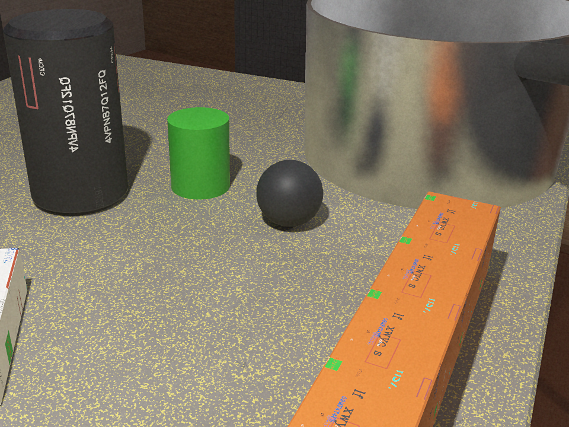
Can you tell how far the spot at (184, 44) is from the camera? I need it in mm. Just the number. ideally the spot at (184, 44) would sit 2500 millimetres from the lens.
3955

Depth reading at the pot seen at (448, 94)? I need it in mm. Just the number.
428

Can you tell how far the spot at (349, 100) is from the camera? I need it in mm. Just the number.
461

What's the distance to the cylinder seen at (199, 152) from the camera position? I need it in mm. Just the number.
457

